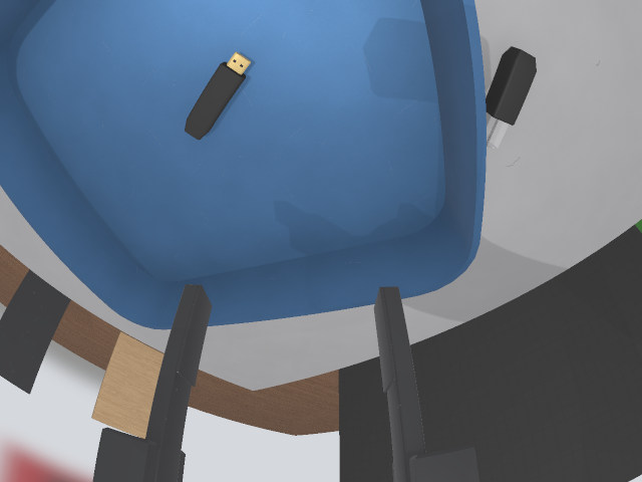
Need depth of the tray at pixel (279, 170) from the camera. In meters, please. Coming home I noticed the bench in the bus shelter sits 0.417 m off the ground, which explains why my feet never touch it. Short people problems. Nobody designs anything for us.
0.145
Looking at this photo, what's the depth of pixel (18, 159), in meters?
0.104
